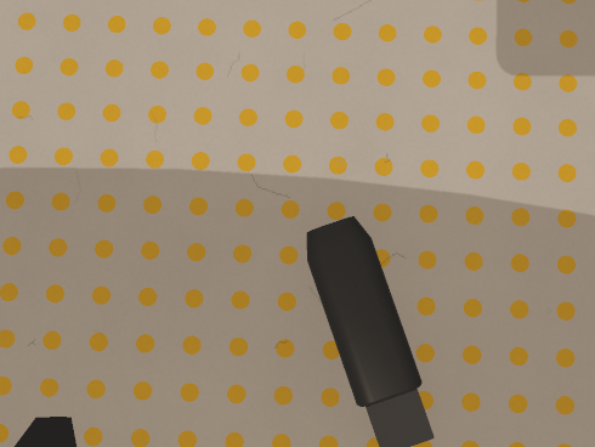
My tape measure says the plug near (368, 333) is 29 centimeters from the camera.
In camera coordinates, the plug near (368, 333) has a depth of 29 centimeters.
